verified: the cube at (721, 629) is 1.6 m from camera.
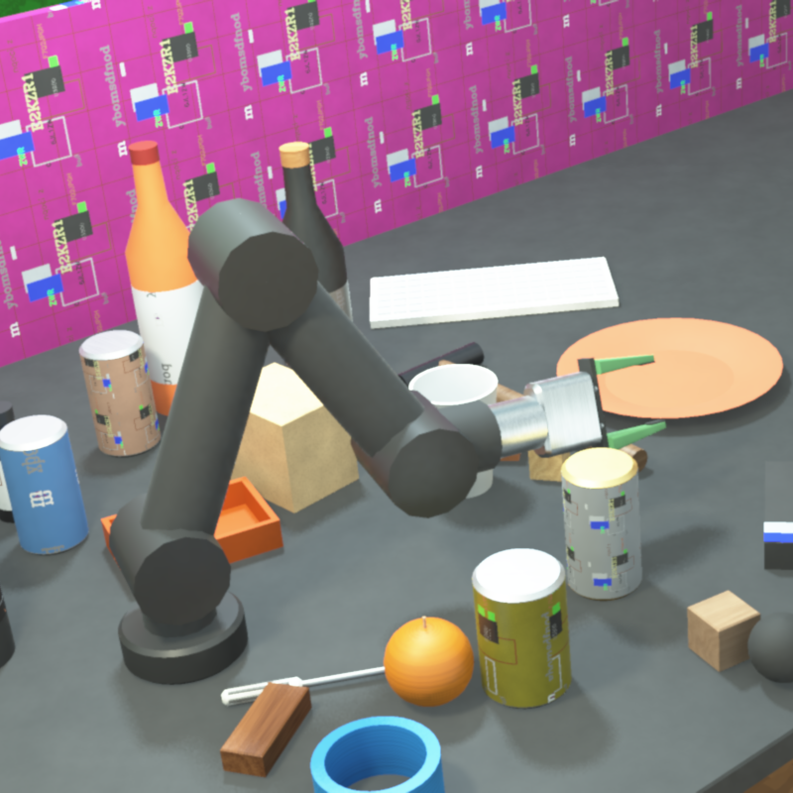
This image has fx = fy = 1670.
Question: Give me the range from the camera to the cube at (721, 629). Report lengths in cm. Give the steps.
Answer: Depth: about 160.0 cm (as stated)
There's nothing to calculate: the depth is 160.0 cm.
